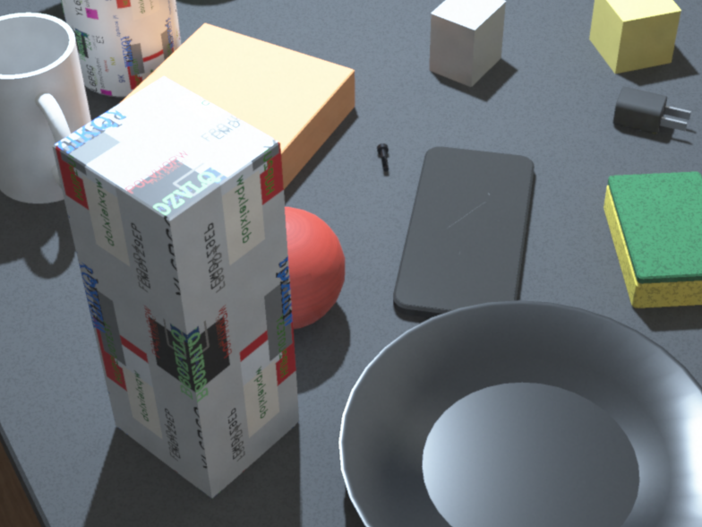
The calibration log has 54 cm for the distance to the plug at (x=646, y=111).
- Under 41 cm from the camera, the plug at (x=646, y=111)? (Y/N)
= N
